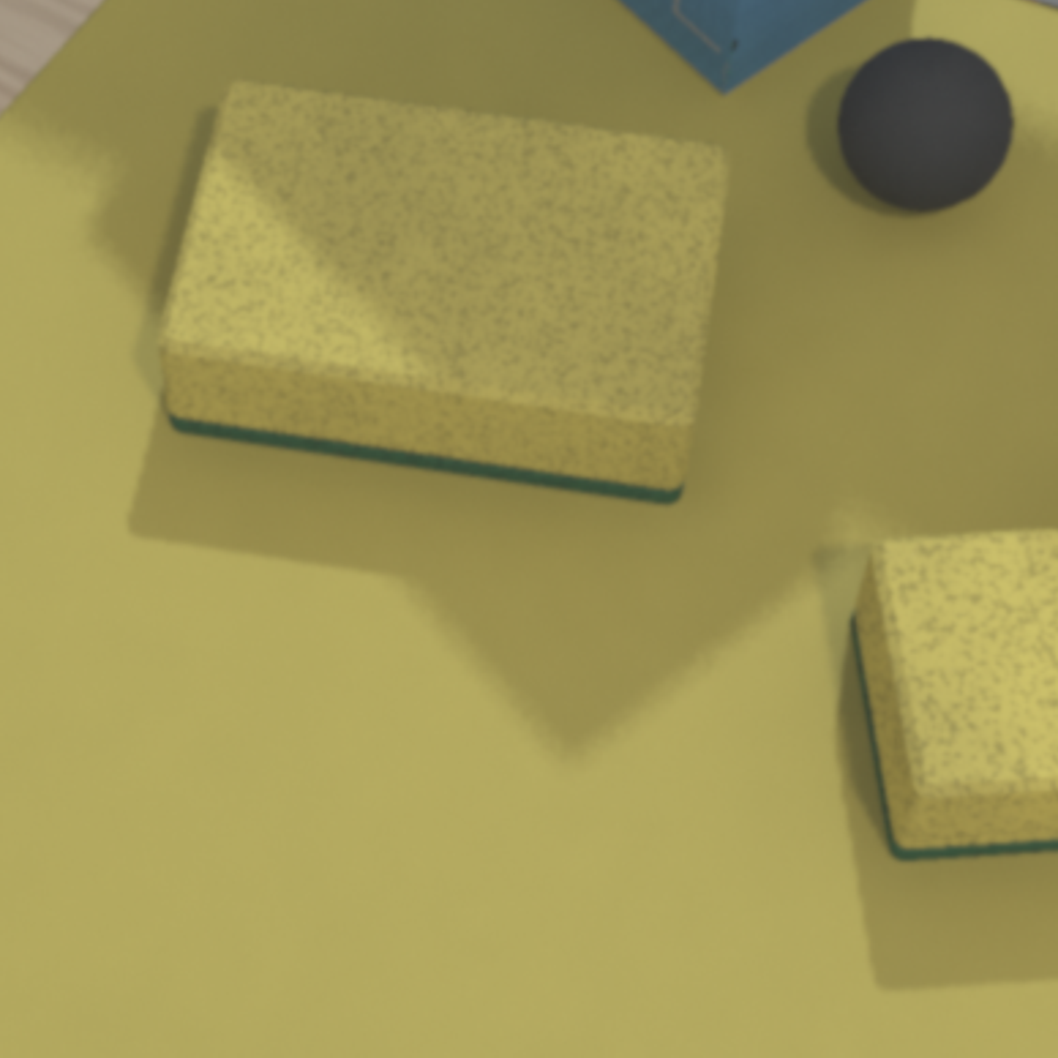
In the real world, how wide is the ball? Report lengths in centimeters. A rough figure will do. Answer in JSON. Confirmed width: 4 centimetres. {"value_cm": 4}
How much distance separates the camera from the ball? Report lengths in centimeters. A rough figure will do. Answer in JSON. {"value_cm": 61}
